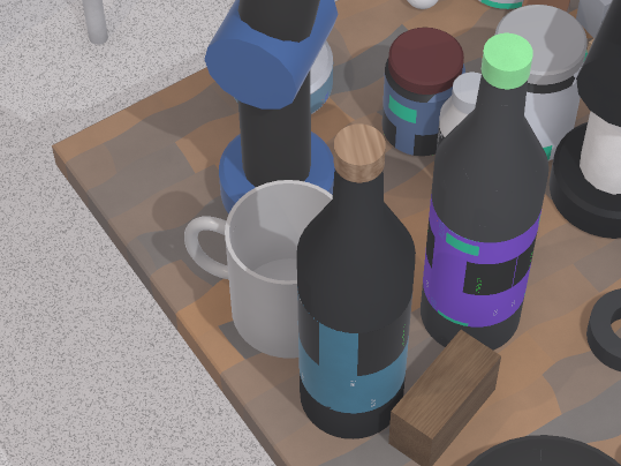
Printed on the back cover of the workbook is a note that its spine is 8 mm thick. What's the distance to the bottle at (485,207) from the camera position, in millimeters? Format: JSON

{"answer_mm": 1061}

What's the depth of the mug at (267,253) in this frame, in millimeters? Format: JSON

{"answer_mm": 1248}

